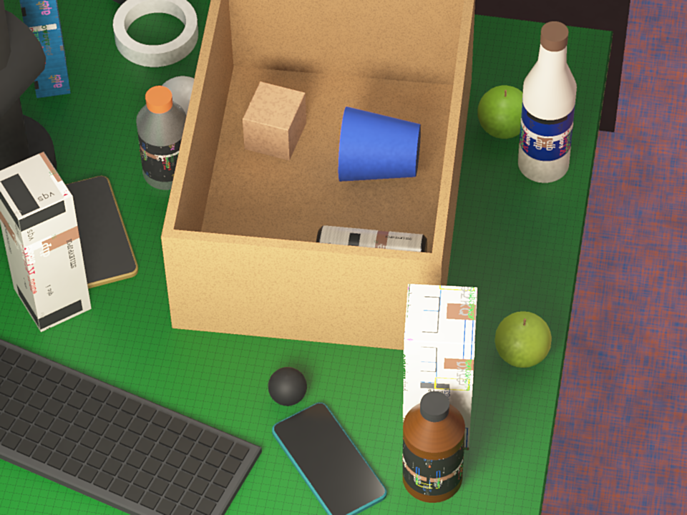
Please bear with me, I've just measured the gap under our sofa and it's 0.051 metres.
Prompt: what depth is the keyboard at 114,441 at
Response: I'd estimate 2.62 metres.

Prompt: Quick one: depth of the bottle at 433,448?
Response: 2.5 metres.

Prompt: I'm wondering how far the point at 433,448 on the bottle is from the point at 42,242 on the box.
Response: Somewhere around 0.48 metres.

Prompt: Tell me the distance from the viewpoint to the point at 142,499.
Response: I'd estimate 2.57 metres.

